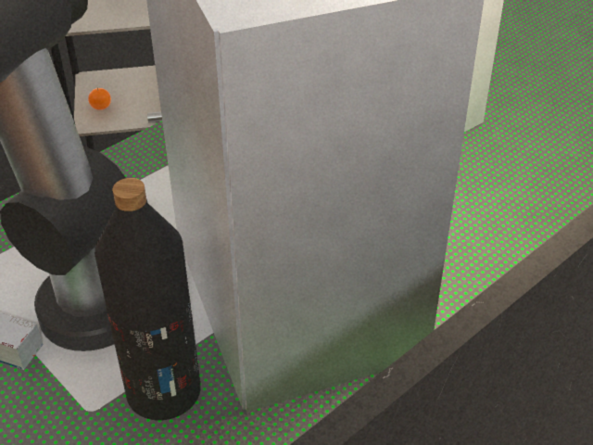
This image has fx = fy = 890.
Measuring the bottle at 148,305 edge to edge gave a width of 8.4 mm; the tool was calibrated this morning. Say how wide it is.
I think there's been a mix-up: it looks like 8.4 cm, not 8.4 mm.
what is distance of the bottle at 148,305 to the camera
89 cm.
